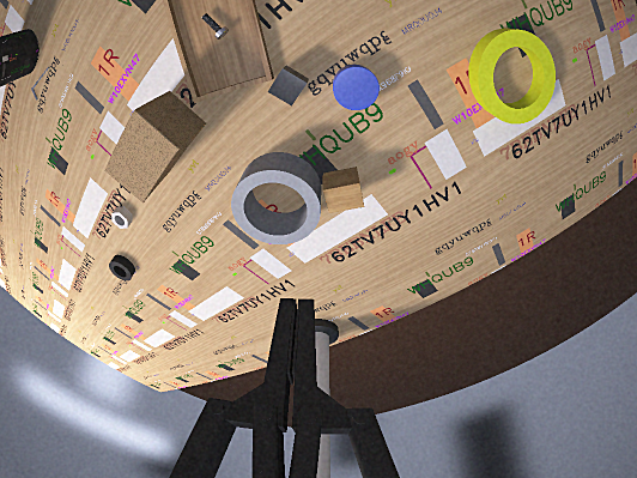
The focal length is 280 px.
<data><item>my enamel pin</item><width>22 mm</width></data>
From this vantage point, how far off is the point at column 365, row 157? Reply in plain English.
The scene depth at the point at column 365, row 157 is 331 mm.
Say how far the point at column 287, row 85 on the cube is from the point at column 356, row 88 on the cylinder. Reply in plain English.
A straight line from the point at column 287, row 85 on the cube to the point at column 356, row 88 on the cylinder would be 68 mm long.
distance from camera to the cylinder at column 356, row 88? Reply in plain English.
The distance between the lens and the cylinder at column 356, row 88 is 256 mm.
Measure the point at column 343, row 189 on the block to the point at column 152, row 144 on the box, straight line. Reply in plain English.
The distance from the point at column 343, row 189 on the block to the point at column 152, row 144 on the box is 212 mm.
